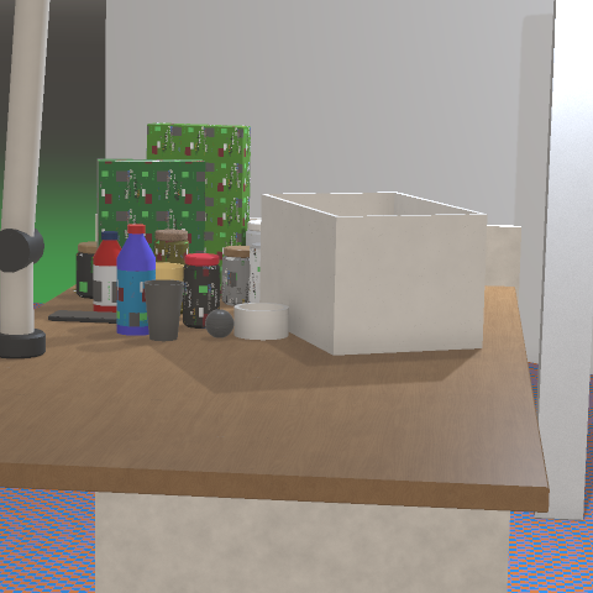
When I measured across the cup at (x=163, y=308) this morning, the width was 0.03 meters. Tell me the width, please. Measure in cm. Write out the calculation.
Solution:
True size = 3.0 cm, as given
There's nothing to calculate: the width is 3.0 cm.
